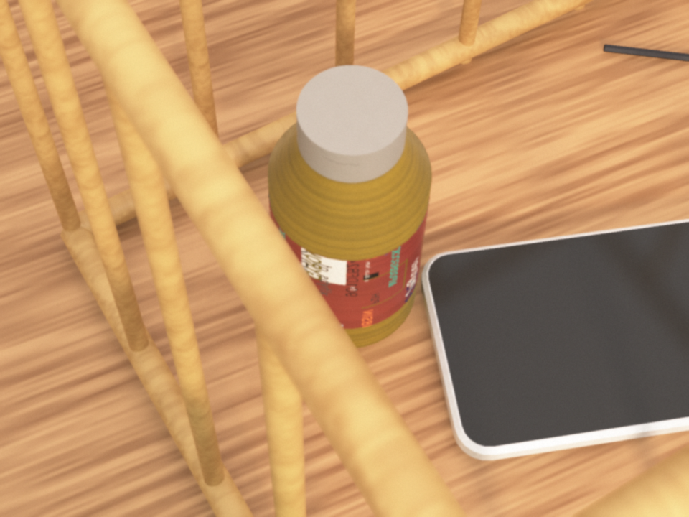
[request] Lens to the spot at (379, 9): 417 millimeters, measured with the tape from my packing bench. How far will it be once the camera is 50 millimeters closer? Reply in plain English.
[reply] Going by the figure you gave, it's 367 millimeters.
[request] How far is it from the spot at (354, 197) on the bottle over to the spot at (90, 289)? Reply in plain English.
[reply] Going straight from the spot at (354, 197) on the bottle to the spot at (90, 289) covers 101 millimeters.
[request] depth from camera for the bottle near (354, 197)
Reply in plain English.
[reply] The depth of the bottle near (354, 197) is 293 millimeters.
